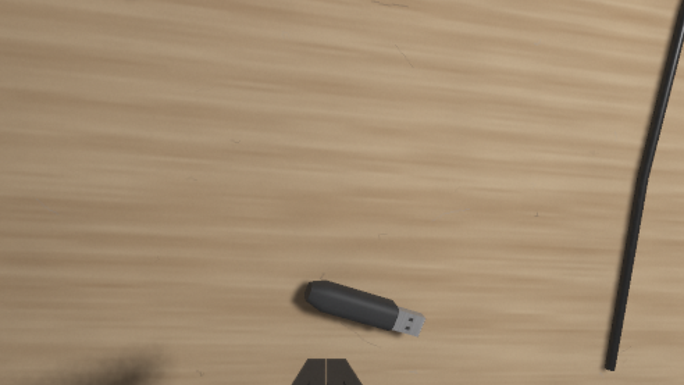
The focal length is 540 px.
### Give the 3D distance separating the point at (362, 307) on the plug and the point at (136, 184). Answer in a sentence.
Between the point at (362, 307) on the plug and the point at (136, 184), the distance is 0.09 m.

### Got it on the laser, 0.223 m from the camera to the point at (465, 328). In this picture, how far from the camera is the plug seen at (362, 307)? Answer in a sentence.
The plug seen at (362, 307) is at a depth of 0.198 m.

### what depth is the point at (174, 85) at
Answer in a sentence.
The z-distance from the camera to the point at (174, 85) is 0.179 m.

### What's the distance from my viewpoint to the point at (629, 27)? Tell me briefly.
The point at (629, 27) is at a depth of 0.211 m.

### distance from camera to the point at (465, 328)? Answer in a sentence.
The point at (465, 328) has a depth from the camera of 0.223 m.

